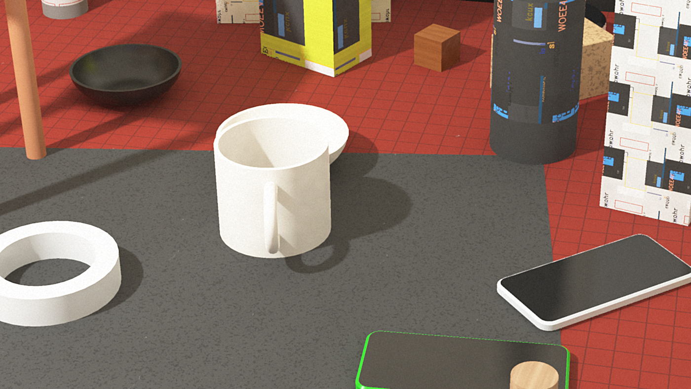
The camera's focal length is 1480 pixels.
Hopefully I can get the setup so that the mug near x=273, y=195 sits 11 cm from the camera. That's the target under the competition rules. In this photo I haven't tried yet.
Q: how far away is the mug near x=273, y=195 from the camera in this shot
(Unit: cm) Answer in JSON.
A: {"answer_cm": 111}
